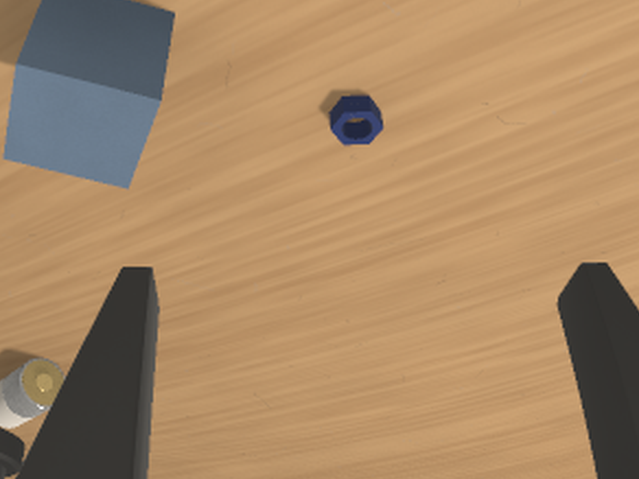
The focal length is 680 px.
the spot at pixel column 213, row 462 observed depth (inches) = 18.1
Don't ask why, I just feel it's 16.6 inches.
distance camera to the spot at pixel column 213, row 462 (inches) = 18.1
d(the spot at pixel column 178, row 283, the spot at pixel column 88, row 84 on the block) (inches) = 5.3
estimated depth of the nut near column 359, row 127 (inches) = 7.5
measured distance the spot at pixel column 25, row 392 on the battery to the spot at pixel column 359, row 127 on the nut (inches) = 8.4
